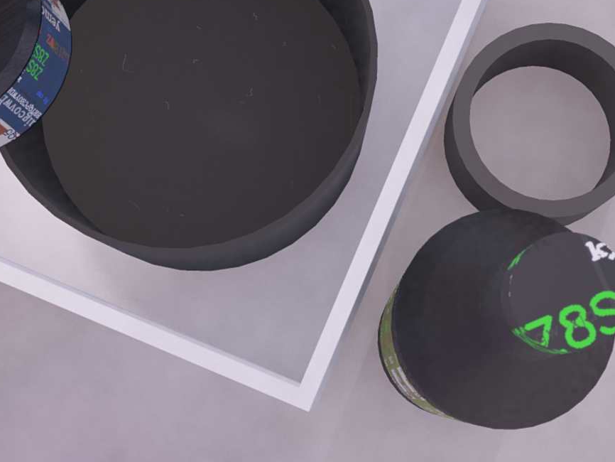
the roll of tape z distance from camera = 23 inches.
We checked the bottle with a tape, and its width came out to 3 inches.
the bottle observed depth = 13 inches.
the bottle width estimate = 3 inches.
